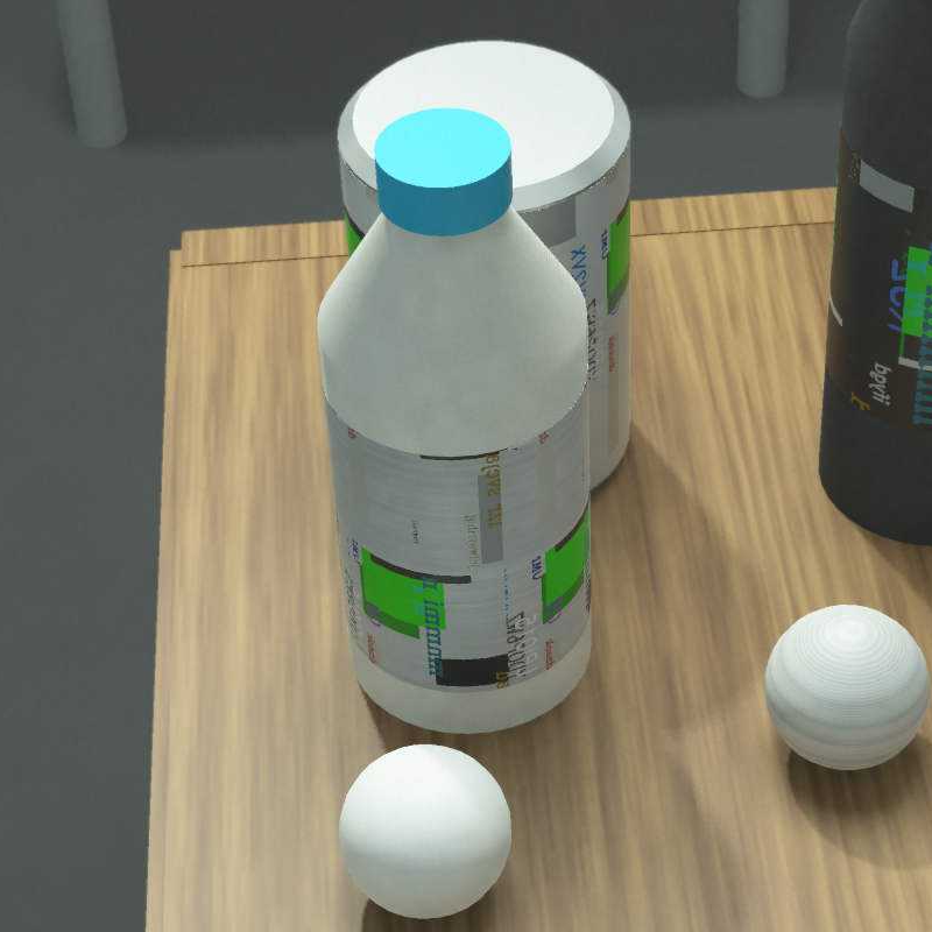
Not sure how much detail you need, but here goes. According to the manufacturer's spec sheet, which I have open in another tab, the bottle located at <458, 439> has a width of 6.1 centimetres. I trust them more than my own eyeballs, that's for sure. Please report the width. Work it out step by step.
True size = 6.1 cm, as given
There's nothing to calculate: the width is 6.1 cm.
